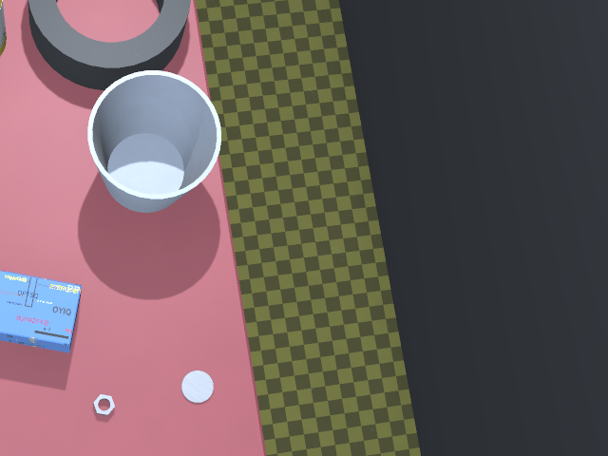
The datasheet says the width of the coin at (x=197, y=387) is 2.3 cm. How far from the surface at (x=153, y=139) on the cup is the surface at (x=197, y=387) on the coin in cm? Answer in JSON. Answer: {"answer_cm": 19}
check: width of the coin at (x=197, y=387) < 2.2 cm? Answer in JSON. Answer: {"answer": false}
